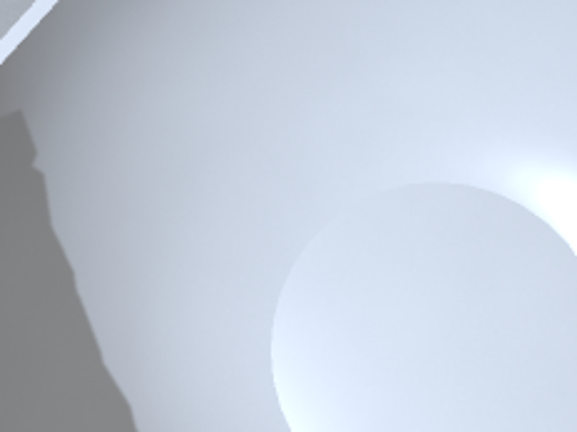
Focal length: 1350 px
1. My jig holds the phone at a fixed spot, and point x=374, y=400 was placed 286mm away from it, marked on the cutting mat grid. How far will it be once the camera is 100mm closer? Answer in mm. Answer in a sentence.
Going by the figure you gave, it's 186mm.
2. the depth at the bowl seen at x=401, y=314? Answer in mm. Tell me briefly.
284mm.
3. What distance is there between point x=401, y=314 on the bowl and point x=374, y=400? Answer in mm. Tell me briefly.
Straight line: 20mm.
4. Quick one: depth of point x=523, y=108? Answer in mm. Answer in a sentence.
That's 270mm.
